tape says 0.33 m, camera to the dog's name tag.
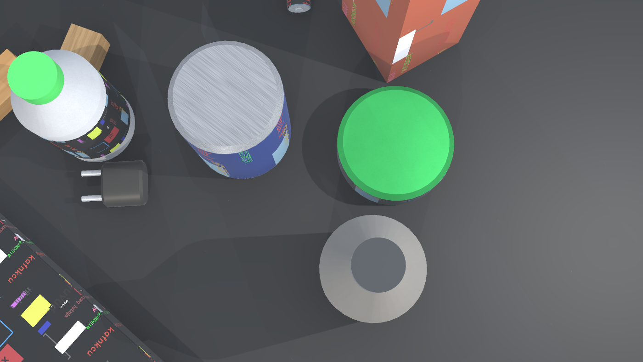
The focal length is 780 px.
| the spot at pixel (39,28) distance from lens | 0.613 m |
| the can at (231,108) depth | 0.49 m |
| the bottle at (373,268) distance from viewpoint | 0.425 m |
